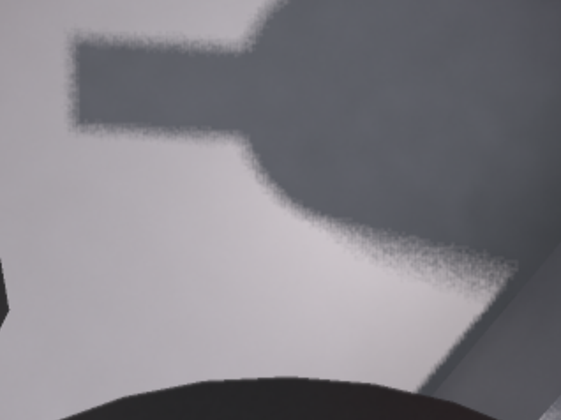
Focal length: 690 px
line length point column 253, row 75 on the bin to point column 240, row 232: 1.9 inches
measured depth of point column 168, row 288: 8.7 inches
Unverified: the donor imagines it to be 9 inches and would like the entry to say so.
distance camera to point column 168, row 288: 8.7 inches
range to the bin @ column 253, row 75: 7.8 inches
